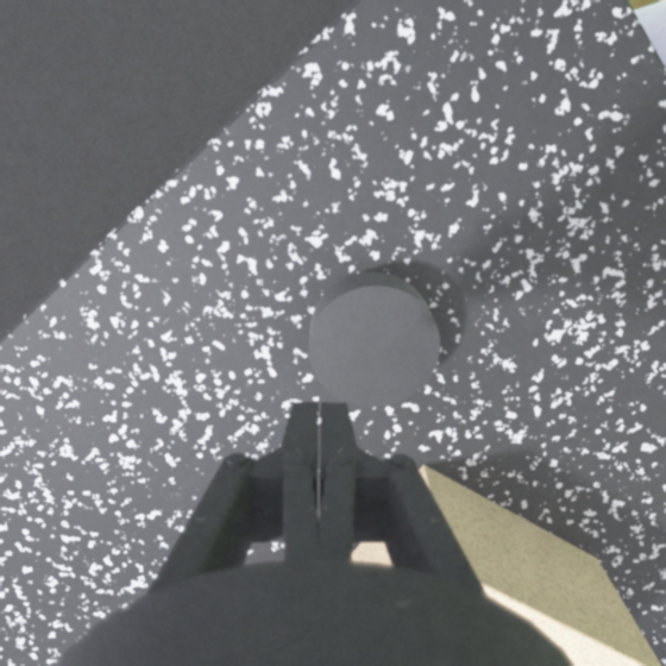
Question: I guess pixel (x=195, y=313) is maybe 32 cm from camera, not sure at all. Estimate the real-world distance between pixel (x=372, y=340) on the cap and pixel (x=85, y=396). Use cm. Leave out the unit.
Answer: 15.1

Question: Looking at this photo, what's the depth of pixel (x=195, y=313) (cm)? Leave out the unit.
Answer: 26.7

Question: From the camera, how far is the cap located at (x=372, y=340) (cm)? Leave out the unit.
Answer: 24.7

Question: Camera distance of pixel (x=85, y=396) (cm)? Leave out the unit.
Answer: 28.3

